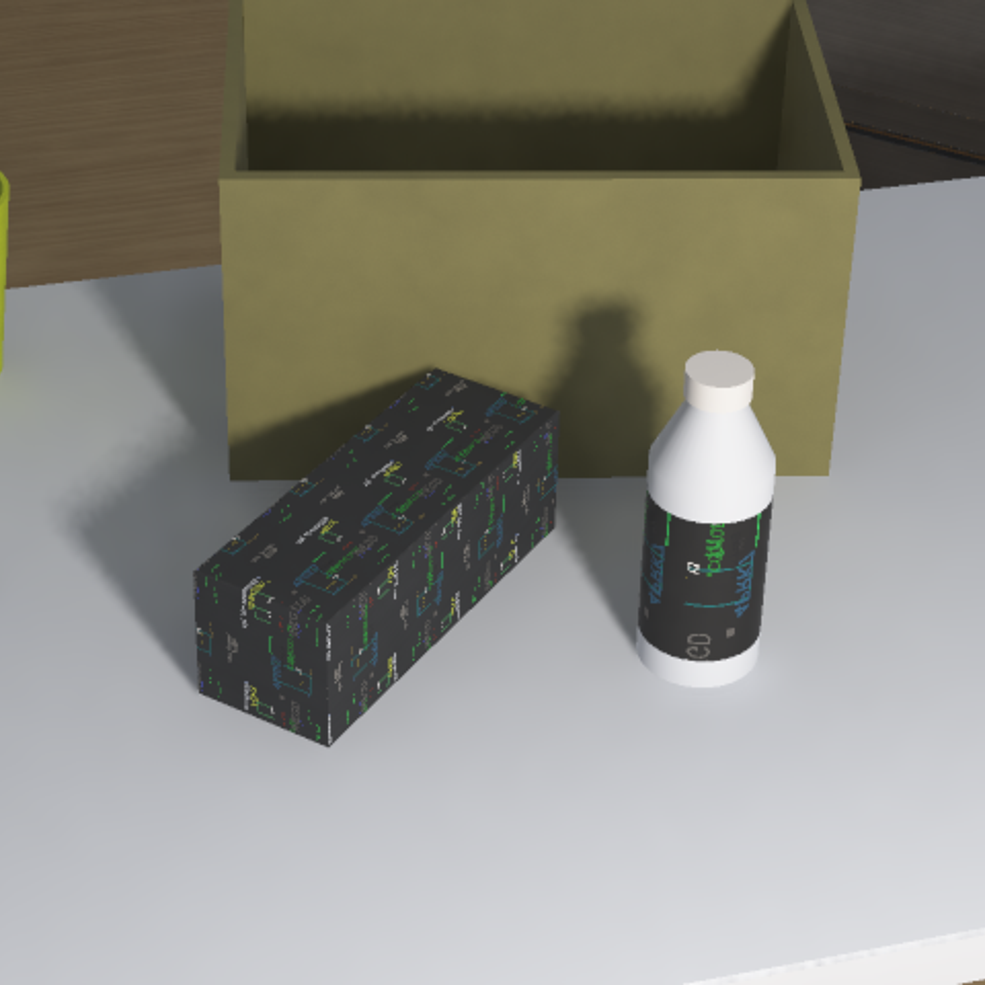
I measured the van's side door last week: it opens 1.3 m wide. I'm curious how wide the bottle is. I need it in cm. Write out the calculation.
Distance from the camera ≈ 128.3 cm
Endpoints: (644, 514), (769, 523)
Size in pixels = √((769 − 644)² + (523 − 514)²) = 125 px
Focal length ≈ 2900 px
Actual size = distance from the camera × size in pixels / focal length = 128.3 × 125 / 2900 = 5.5 cm
